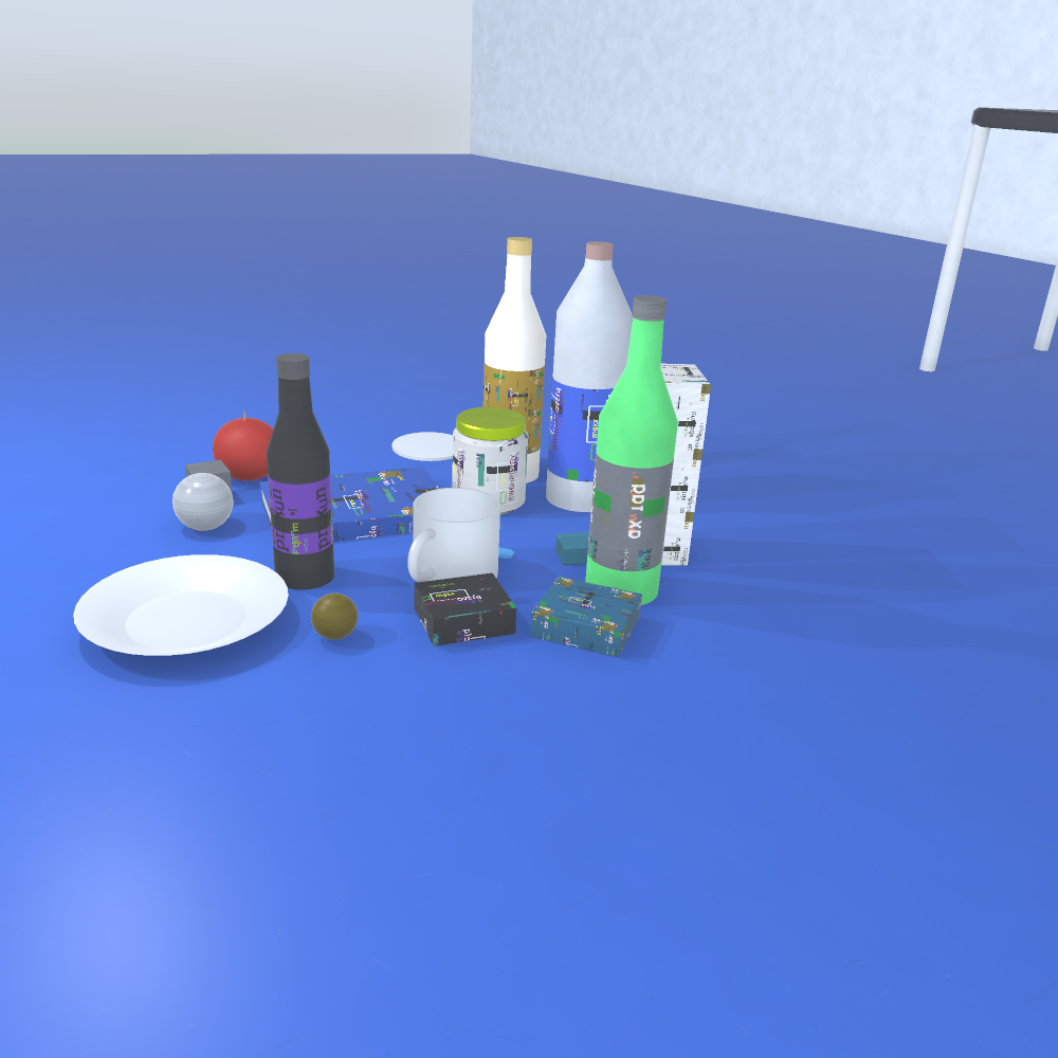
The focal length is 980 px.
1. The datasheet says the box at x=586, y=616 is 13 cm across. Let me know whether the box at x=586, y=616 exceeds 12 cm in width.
yes
